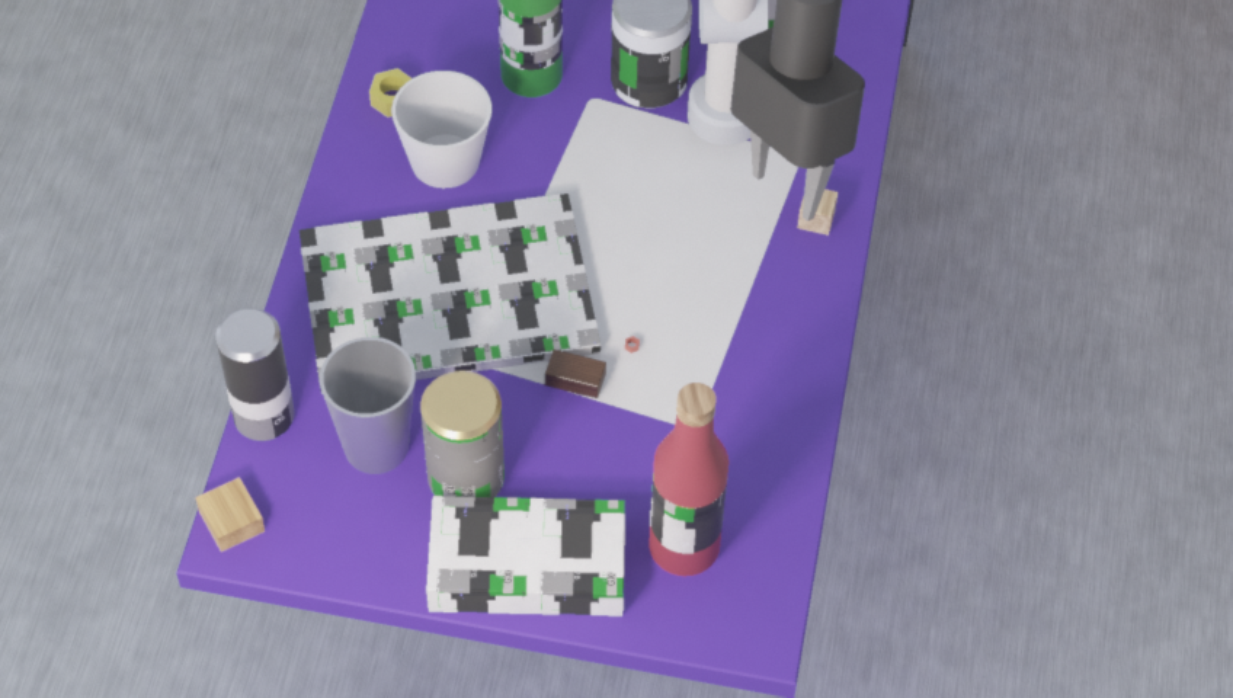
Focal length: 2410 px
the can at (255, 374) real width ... 0.05 metres.
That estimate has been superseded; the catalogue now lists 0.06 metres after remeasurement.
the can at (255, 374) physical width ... 0.06 metres.
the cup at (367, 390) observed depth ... 2.46 metres.
